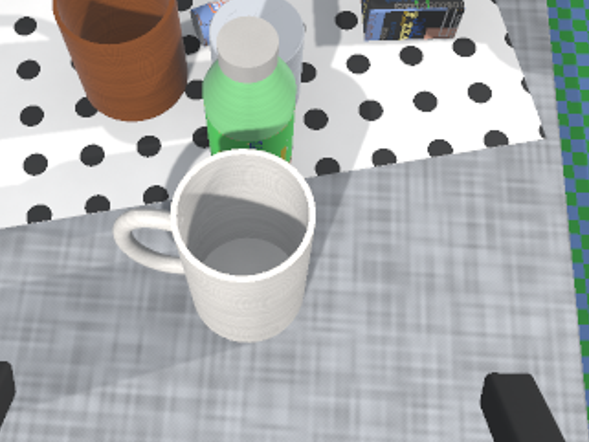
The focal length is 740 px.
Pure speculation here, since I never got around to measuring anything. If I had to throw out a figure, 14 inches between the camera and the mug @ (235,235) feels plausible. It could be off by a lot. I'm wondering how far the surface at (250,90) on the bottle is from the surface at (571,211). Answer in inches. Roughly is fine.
38
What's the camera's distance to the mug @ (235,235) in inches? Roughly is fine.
18
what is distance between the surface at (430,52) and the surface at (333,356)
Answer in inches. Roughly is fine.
9
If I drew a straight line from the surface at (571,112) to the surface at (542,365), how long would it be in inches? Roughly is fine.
37
